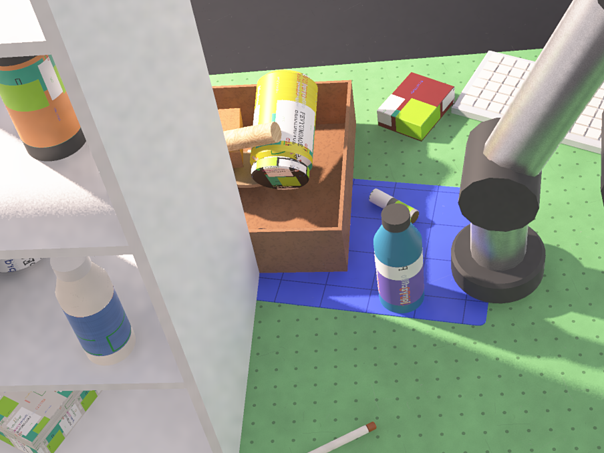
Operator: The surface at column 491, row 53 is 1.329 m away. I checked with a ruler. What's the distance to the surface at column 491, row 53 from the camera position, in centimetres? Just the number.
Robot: 132.9
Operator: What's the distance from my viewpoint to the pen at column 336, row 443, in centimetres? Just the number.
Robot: 96.3
